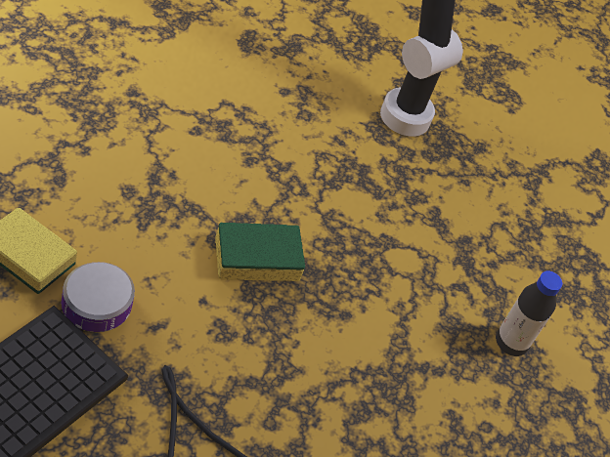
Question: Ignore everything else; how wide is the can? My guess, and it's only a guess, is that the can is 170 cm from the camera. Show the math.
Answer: Depth: about 128.2 cm
Opposite edges: (62, 296), (133, 296)
Size in pixels = 133 - 62 = 71 px
Focal length: about 1060 px
Physical size = depth * size in pixels / focal length = 128.2 * 71 / 1060 = 8.6 cm
